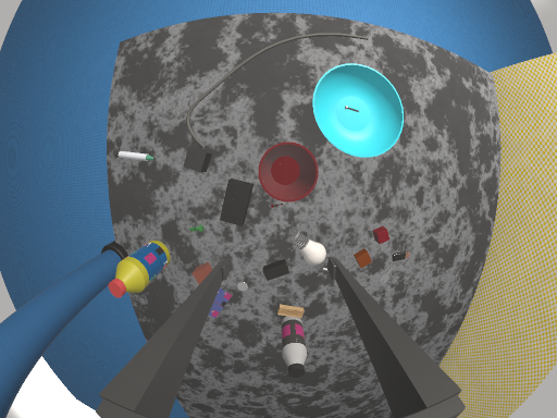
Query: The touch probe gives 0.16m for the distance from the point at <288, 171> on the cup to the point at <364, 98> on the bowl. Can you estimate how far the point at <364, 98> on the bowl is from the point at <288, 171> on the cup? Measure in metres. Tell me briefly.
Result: Straight line: 0.16m.
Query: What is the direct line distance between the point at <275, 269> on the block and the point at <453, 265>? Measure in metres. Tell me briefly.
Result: I get 0.367m.
